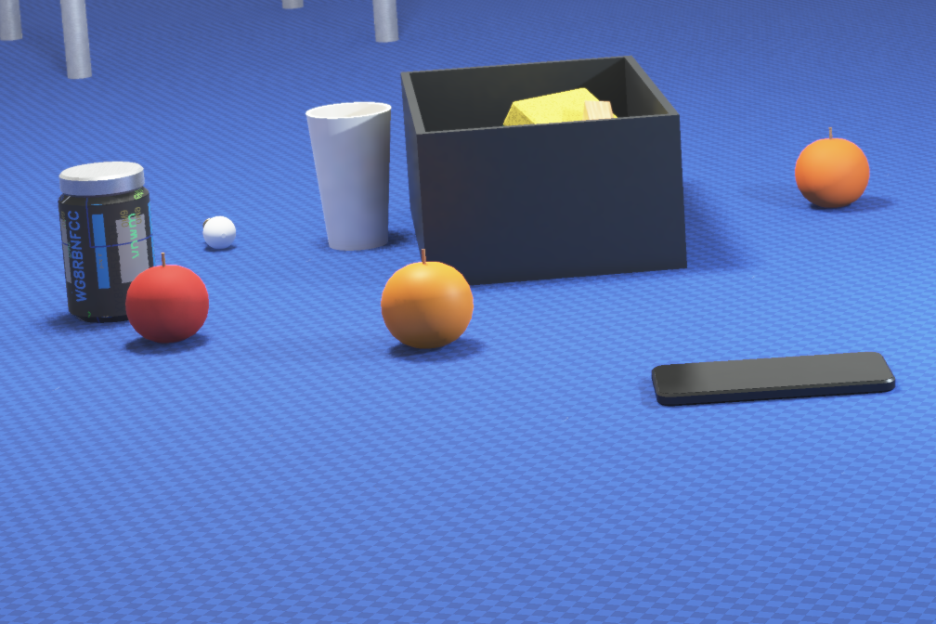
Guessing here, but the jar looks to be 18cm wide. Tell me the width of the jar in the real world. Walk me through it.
Depth ≈ 207.8 cm
Edge pixels: (63, 246), (152, 237)
Size in the image = √((152 - 63)² + (246 - 237)²) = 89 px
Focal length ≈ 2790 px
Real size = depth · size in the image / focal length = 207.8 · 89 / 2790 = 6.6 cm
